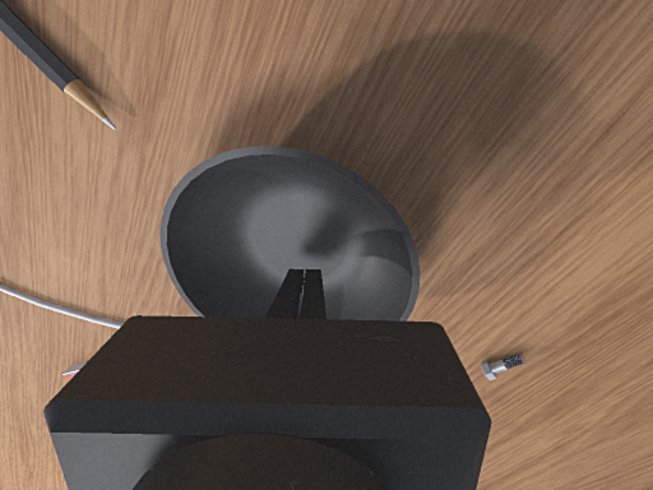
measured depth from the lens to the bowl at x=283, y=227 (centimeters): 17.7
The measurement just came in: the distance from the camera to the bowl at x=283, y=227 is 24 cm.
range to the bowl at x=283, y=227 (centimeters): 24
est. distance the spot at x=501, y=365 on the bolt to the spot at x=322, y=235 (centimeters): 16.4
